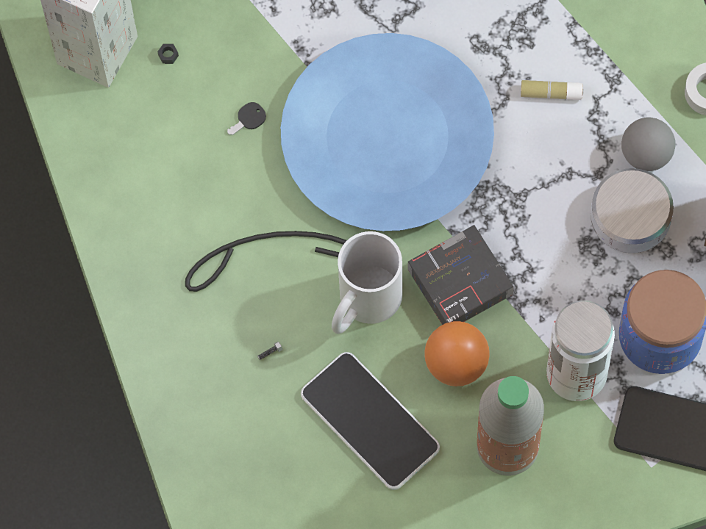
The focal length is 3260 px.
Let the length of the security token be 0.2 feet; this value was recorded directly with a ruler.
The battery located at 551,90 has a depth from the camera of 11.4 feet.
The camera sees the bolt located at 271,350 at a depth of 11.1 feet.
